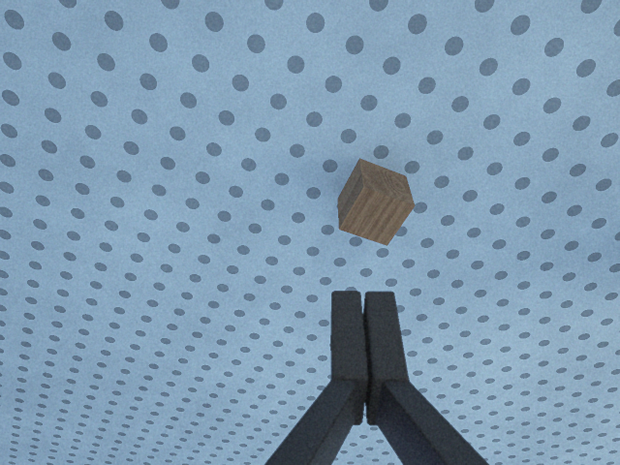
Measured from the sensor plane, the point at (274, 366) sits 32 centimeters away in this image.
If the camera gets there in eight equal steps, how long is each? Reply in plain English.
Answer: That comes to 4 centimeters.
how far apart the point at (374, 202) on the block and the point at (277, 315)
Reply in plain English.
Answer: In the real scene, the point at (374, 202) on the block and the point at (277, 315) are separated by 12.6 centimeters, point to point.
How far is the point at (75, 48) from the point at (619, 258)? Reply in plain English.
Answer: The Euclidean distance from the point at (75, 48) to the point at (619, 258) measures 30.1 centimeters.
